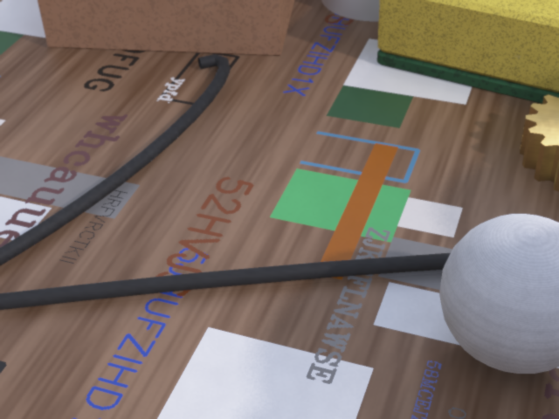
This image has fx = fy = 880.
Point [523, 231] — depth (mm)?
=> 224 mm
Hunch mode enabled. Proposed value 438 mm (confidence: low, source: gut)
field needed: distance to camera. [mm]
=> 224 mm
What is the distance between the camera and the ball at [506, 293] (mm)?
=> 218 mm
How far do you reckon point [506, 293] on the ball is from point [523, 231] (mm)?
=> 18 mm
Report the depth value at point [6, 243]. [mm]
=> 285 mm
